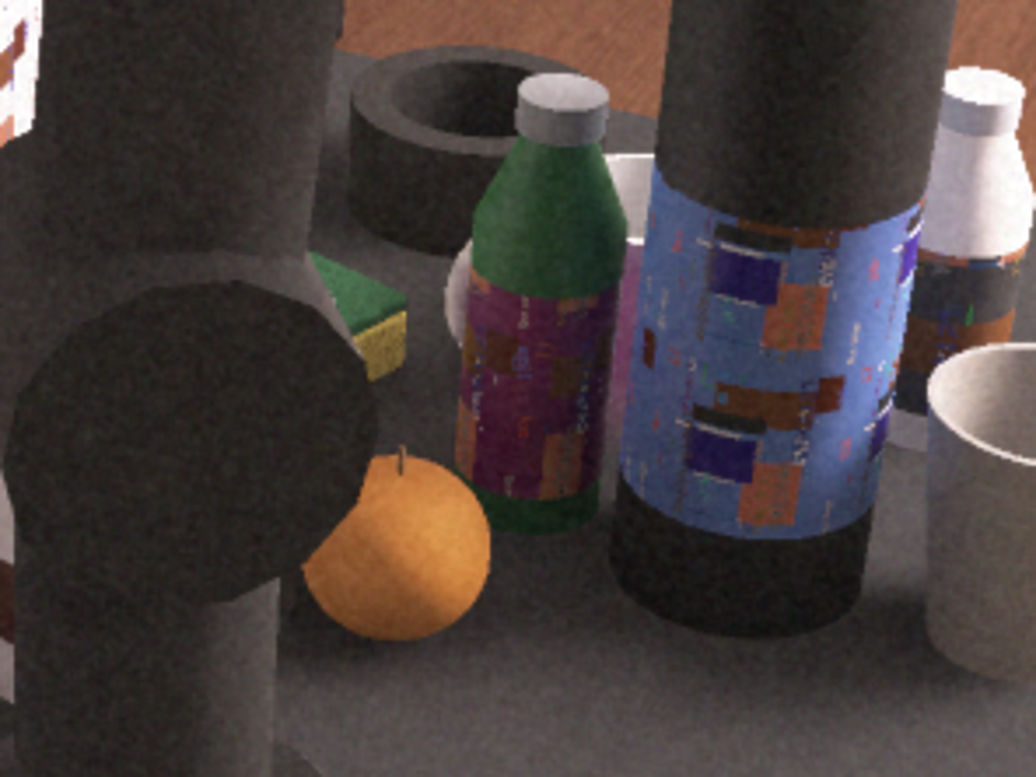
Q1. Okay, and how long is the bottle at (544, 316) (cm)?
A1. 16.5 cm

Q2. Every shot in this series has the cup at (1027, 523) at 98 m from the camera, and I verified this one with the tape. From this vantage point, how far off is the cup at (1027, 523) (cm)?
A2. It looks closer to 97.8 cm, so I'd double-check that 98 m.

